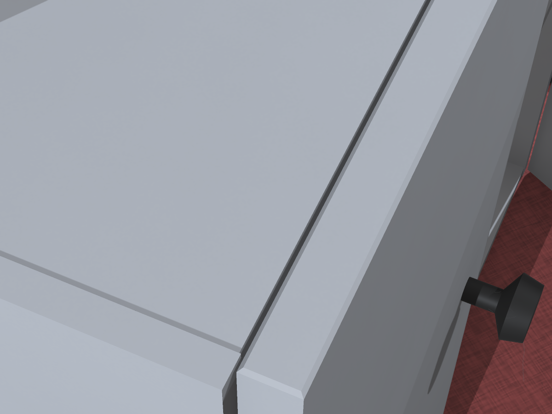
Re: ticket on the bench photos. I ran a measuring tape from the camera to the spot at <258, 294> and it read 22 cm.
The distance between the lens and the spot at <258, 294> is 22 cm.
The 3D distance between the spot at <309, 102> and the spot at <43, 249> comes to 5.6 cm.
